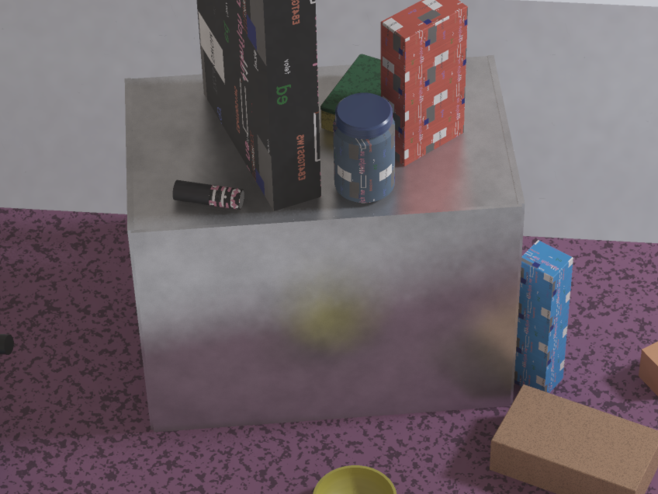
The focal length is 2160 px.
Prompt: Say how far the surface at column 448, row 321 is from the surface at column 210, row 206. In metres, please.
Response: 0.29

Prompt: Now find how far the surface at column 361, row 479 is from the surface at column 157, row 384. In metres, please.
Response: 0.24

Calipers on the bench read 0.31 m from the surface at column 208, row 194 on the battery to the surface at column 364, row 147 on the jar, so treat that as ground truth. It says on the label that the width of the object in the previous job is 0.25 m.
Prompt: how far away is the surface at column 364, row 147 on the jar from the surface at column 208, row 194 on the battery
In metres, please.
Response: 0.31

